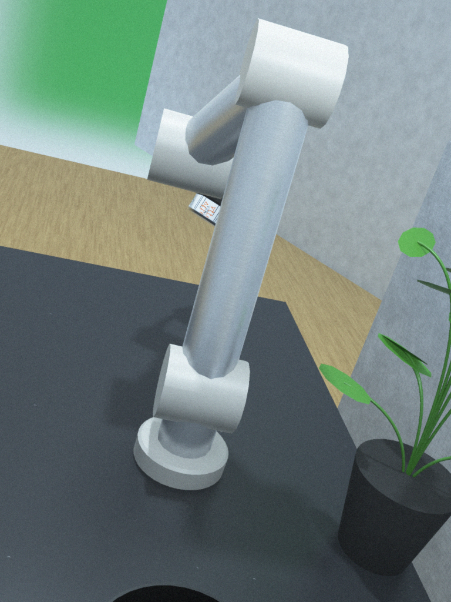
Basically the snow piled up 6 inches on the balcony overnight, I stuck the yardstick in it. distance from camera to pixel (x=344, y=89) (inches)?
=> ~162.6 inches
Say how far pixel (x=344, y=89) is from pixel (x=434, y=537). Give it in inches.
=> ~130.6 inches
